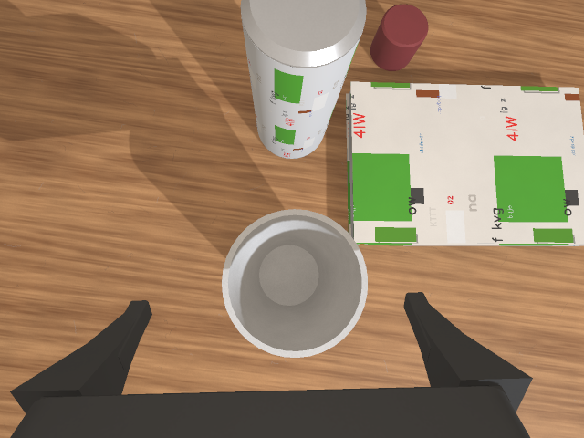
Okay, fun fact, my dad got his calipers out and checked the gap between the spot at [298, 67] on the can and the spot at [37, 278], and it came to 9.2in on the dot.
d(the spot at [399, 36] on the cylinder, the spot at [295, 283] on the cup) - 7.4in
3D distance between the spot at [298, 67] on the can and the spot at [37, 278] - 9.2in
